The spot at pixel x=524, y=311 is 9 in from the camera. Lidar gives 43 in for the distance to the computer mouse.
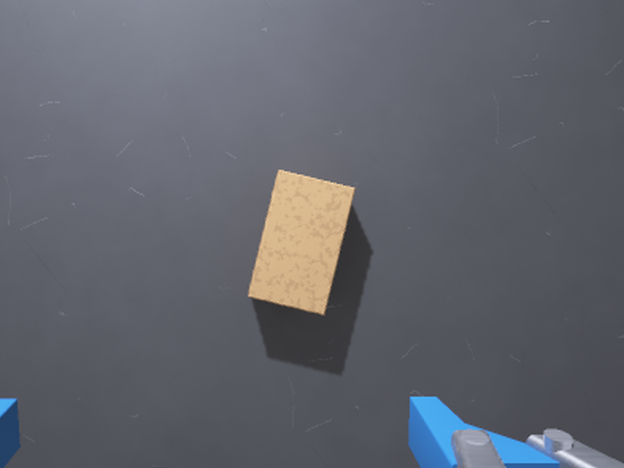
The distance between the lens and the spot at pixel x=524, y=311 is 9 in.
